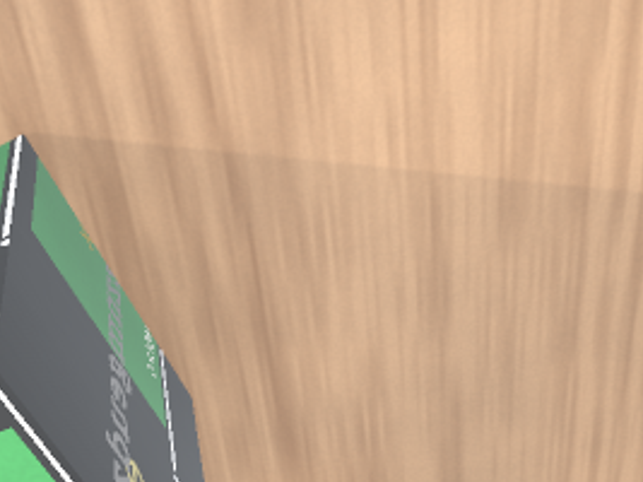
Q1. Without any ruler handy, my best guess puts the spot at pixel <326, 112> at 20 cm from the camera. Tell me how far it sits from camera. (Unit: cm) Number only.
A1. 15.7

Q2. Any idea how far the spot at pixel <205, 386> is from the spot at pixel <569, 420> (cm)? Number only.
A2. 7.9

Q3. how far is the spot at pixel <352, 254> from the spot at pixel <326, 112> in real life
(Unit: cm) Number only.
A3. 3

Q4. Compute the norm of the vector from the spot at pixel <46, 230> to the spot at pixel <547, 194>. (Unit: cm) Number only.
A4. 9.1

